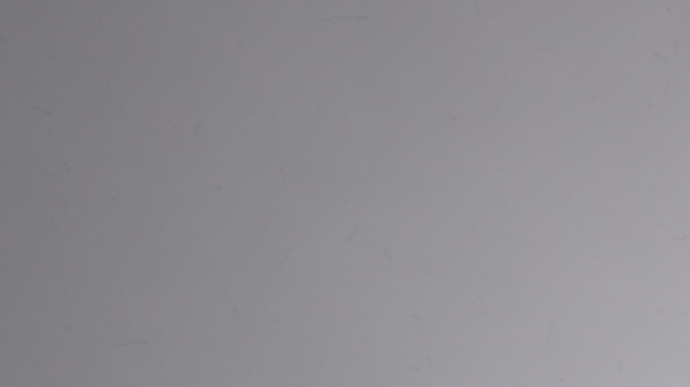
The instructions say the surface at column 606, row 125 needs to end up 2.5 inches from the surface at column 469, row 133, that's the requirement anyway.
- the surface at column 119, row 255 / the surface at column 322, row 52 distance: 4.8 inches.
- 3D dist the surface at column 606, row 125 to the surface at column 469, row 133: 2.1 inches.
